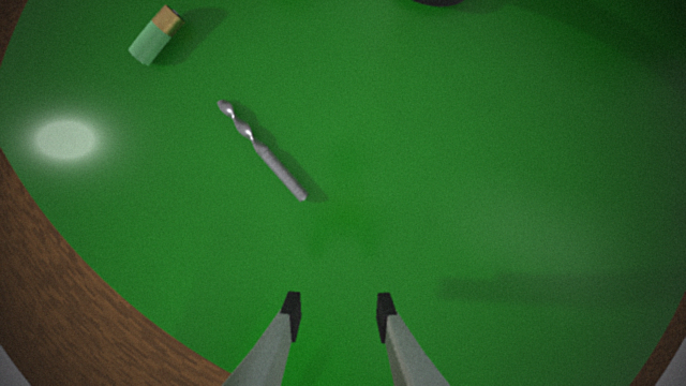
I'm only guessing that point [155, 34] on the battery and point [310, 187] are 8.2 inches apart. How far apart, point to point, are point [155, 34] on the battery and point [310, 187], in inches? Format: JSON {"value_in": 7.3}
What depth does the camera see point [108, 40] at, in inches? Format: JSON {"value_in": 7.6}
